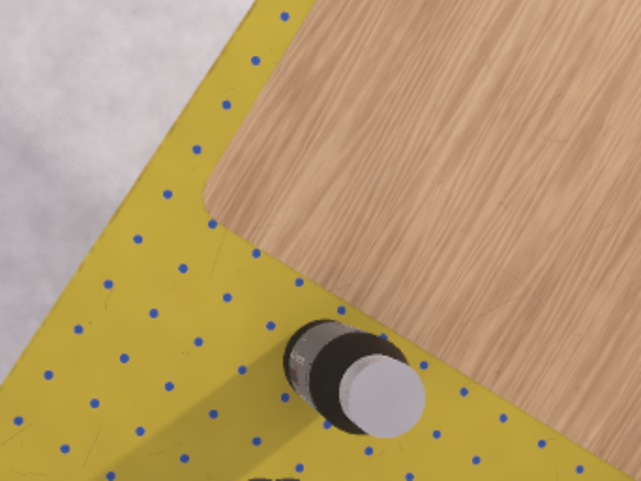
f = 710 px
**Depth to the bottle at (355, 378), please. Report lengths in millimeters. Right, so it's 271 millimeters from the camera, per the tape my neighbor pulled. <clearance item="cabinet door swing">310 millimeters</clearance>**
271

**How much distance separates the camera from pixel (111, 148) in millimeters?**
1013

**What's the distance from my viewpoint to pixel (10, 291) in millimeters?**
973

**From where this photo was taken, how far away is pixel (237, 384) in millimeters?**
351

